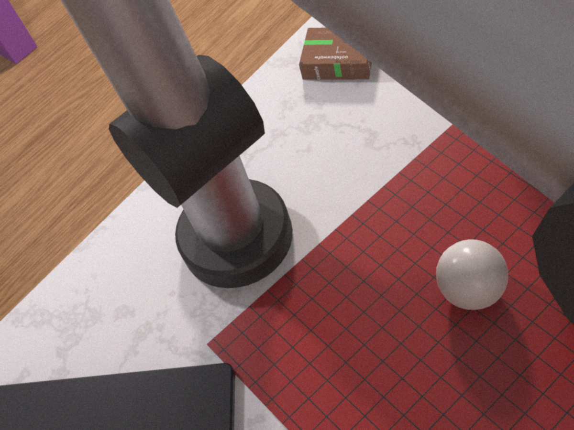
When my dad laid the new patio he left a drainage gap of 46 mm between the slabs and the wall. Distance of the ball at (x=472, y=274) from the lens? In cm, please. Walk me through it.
Physical span ≈ 6.6 cm
Edge pixels: (446, 249), (497, 299)
Span in the image = √((497 − 446)² + (299 − 249)²) = 71 px
Focal length ≈ 740 px
Depth = focal length × physical span / span in the image = 740 × 6.6 / 71 = 68.8 cm
